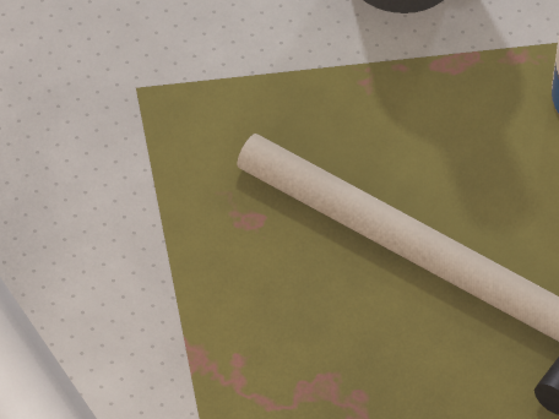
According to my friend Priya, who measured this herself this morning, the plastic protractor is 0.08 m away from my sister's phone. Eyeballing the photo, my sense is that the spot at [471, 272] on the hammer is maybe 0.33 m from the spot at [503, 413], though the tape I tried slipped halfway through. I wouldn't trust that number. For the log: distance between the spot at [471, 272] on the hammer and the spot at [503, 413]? I get 0.1 m.
